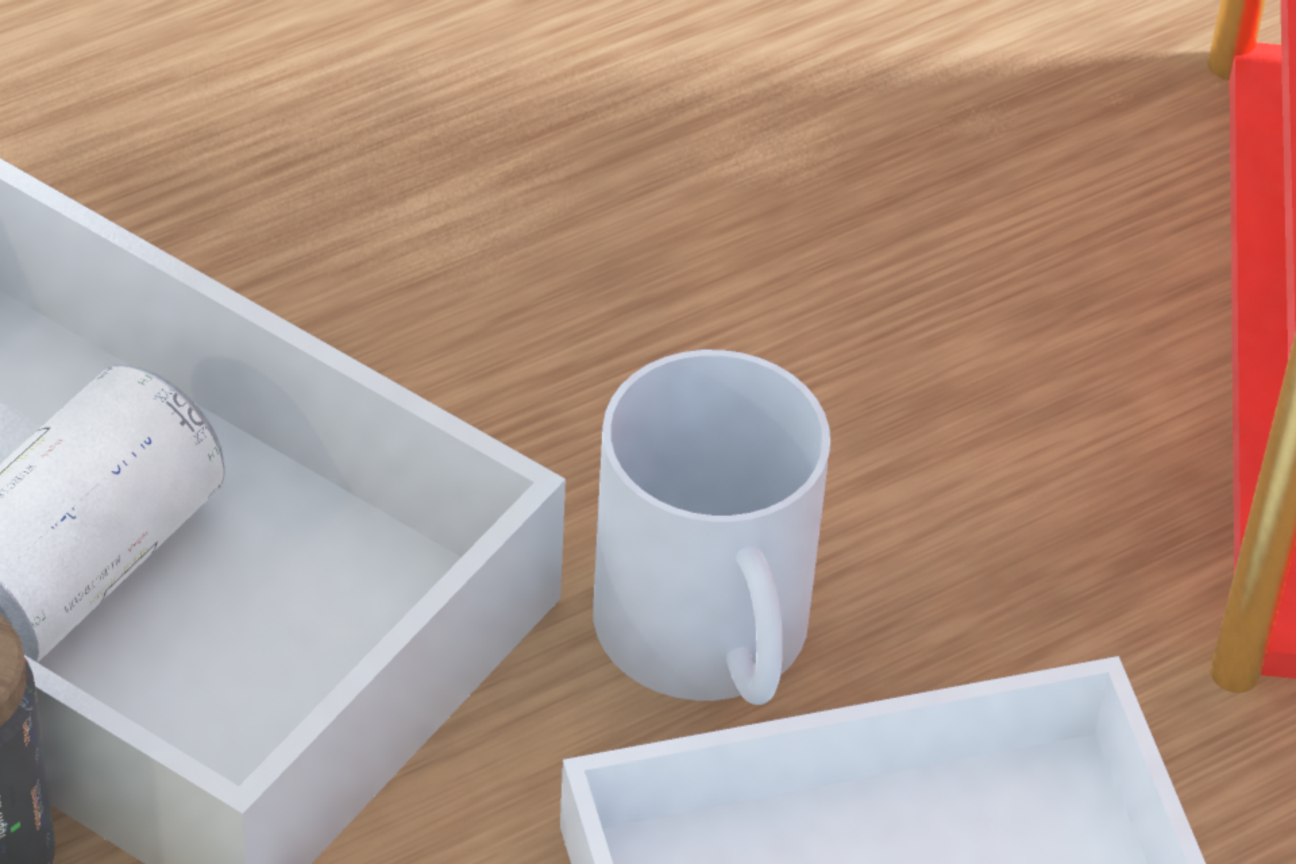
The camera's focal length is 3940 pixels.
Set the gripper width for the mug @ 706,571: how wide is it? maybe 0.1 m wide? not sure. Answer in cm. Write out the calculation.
Distance from the camera ≈ 152.4 cm
Edge pixels: (599, 511), (819, 538)
Apparent size = √((819 − 599)² + (538 − 511)²) = 222 px
Actual size = distance from the camera × apparent size ÷ focal length = 152.4 × 222 ÷ 3940 = 8.6 cm
